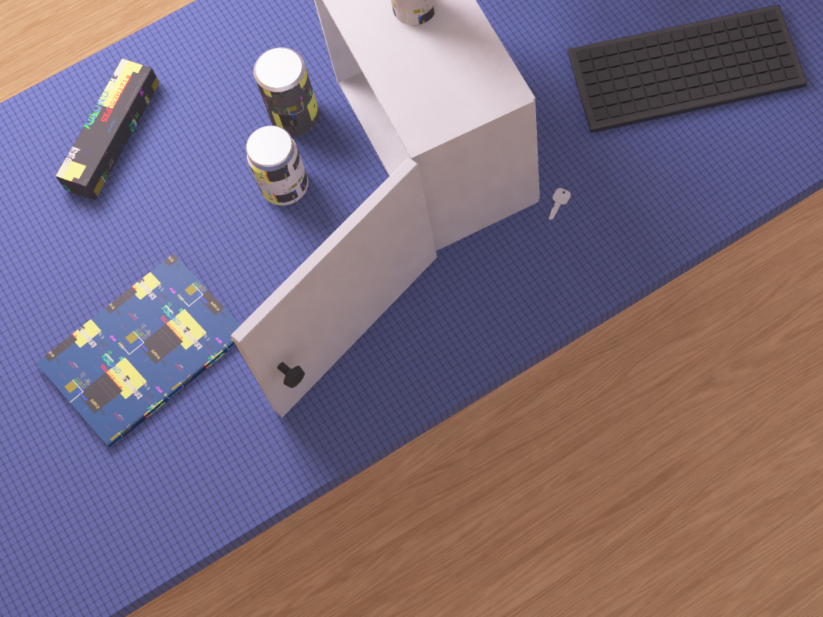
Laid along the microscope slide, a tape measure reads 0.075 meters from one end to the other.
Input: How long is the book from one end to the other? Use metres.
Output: The true length of the book, not its pixel size, is 0.2 meters.
